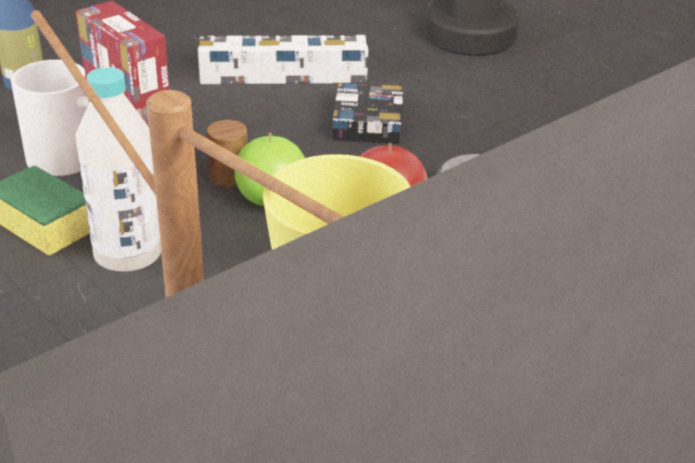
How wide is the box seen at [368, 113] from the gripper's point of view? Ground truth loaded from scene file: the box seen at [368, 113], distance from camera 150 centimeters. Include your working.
Depth ≈ 150.0 cm (from the question)
Edges: (334, 111), (401, 115)
Apparent size = √((401 - 334)² + (115 - 111)²) = 67 px
Focal length ≈ 1070 px
Real size = depth · apparent size / focal length = 150.0 · 67 / 1070 = 9.4 cm
